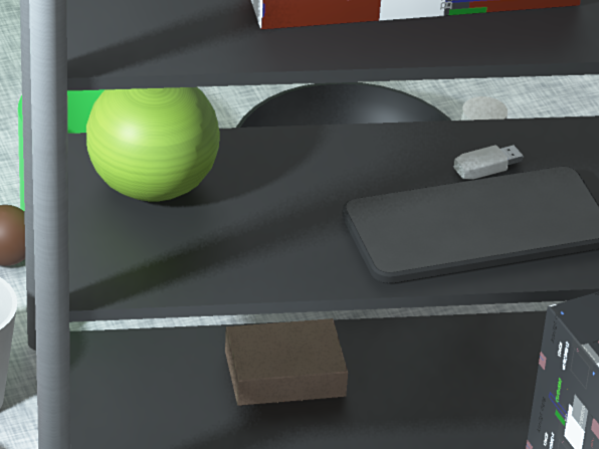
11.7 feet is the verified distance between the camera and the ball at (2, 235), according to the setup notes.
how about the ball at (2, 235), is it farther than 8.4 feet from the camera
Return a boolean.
True
